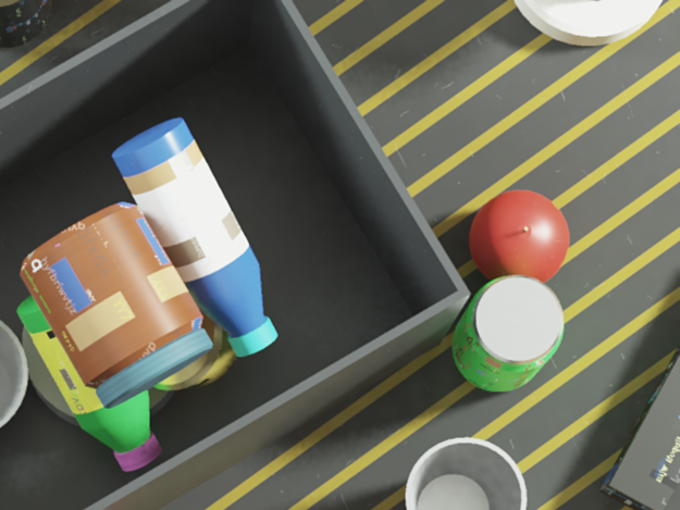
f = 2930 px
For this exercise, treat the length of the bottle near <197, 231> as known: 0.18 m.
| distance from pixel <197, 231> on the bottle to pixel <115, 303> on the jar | 0.09 m |
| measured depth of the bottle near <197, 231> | 2.1 m |
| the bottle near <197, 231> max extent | 0.18 m |
